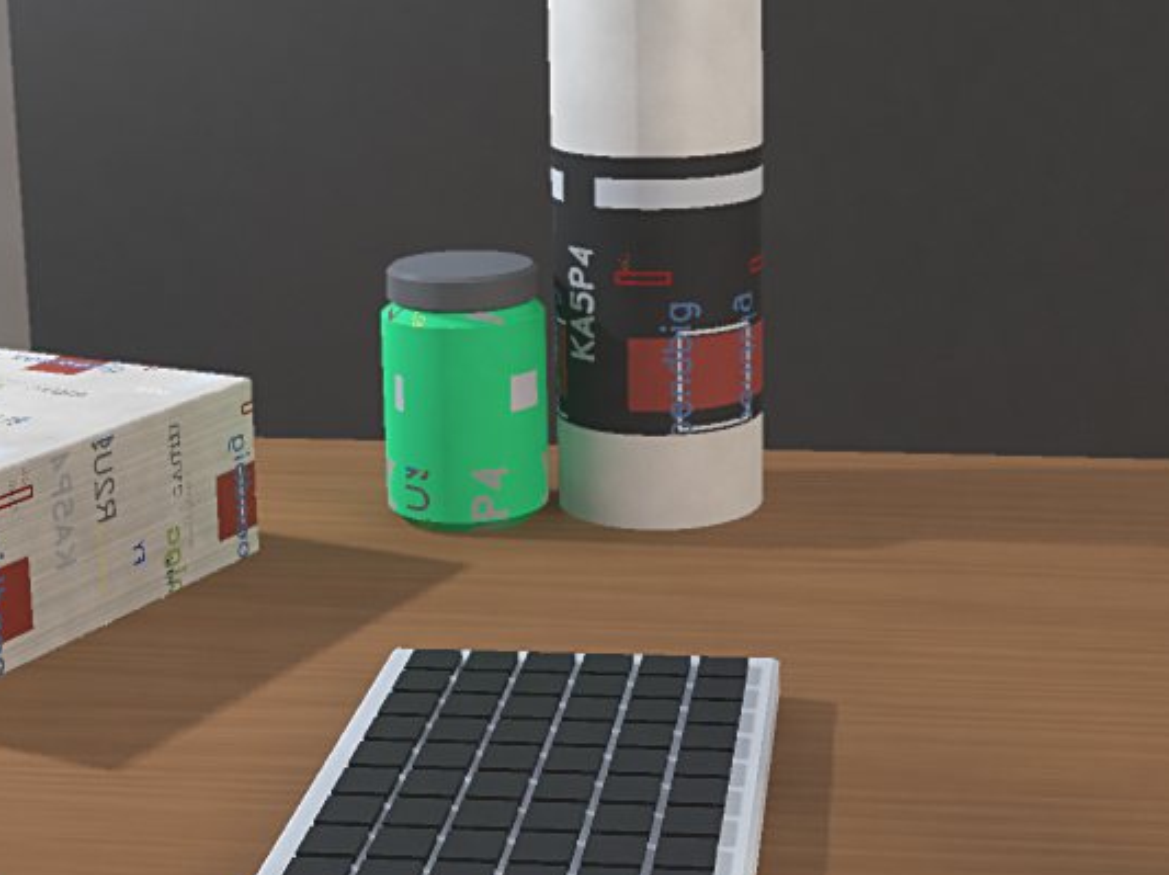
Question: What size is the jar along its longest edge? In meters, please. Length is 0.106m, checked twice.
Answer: You said it's 0.106m.

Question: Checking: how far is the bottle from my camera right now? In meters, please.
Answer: 0.798m.

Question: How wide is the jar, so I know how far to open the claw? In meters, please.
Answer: 0.06m

